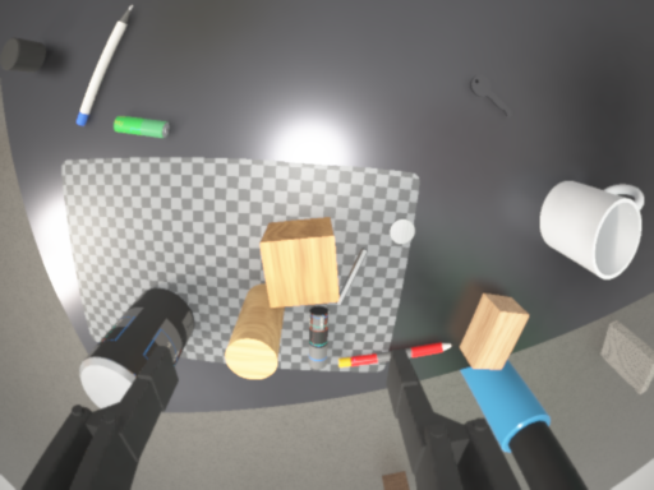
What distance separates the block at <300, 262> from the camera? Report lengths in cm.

About 24 cm from the camera.

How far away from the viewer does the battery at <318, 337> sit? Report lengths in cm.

Its depth is about 30 cm.

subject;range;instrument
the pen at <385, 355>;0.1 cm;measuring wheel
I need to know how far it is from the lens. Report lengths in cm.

It looks closer to 32 cm, so I'd double-check that 0.1 cm.

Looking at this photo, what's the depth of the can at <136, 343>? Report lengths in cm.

I'd say 21 cm.

